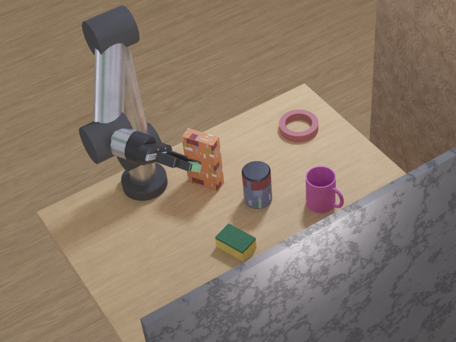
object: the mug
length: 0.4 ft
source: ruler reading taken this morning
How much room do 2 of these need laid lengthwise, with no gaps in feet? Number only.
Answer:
0.8
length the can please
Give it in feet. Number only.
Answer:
0.4
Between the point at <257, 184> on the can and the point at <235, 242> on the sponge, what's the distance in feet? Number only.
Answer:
0.5
